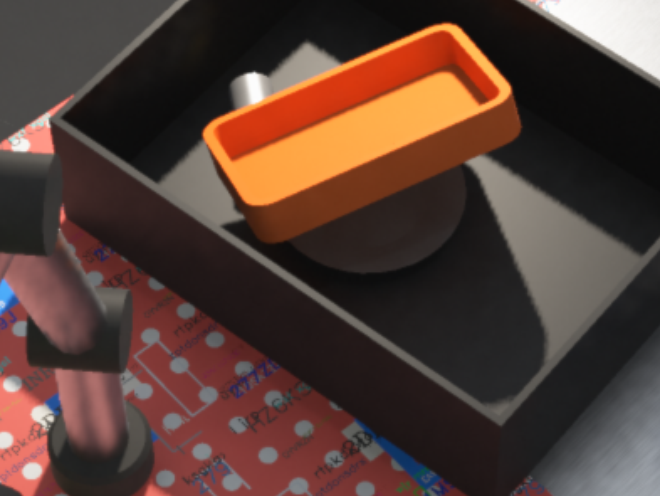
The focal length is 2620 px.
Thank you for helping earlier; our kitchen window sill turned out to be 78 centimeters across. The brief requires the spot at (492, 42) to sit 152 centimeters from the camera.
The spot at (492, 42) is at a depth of 198 centimeters.
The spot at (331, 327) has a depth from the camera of 178 centimeters.
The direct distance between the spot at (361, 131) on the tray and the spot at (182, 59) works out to 15 centimeters.
